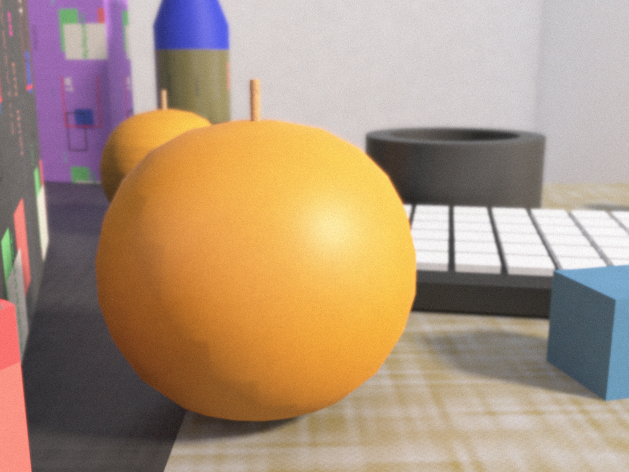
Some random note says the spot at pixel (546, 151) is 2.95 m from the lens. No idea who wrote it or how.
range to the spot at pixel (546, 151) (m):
3.79
